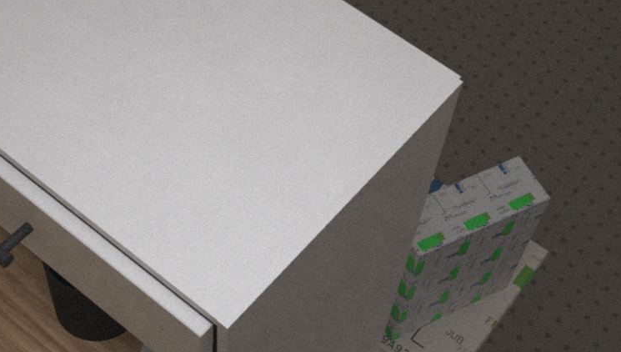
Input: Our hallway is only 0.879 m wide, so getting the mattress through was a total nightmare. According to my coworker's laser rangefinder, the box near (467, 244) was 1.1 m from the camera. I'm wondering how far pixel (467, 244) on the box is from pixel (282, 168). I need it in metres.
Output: Approximately 0.413 m.
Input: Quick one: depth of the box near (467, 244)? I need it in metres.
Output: 1.1 m.
